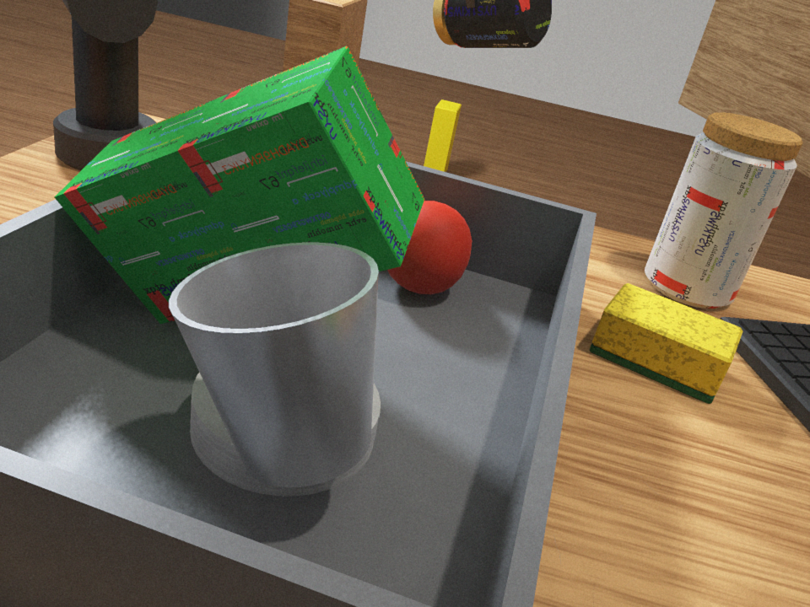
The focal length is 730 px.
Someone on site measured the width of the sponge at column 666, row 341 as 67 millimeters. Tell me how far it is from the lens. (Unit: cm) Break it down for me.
Physical span ≈ 6.7 cm (given)
Edges: (602, 316), (728, 367)
Span in the image = √((728 - 602)² + (367 - 316)²) = 136 px
Distance from the camera = focal length · physical span / span in the image = 730 · 6.7 / 136 = 36.0 cm
